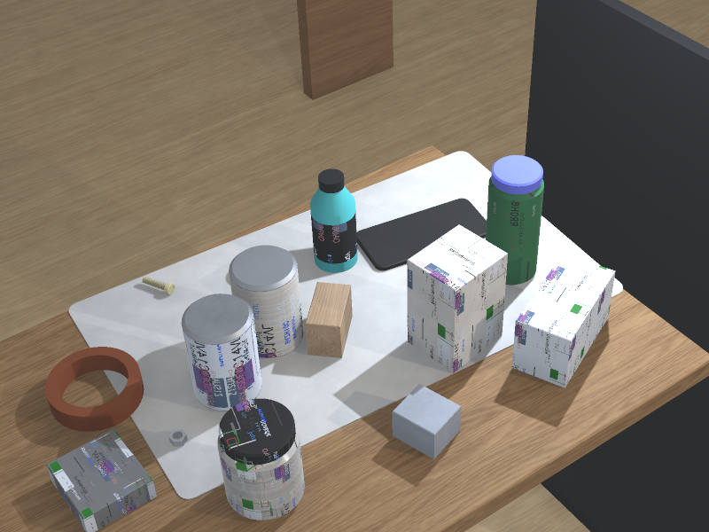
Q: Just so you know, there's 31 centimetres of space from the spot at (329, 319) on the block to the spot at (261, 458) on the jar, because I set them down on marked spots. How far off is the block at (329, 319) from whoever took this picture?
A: about 163.2 centimetres
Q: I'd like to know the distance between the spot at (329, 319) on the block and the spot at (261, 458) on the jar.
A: 31 centimetres
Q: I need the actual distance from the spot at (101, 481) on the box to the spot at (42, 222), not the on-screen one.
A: about 223.9 centimetres
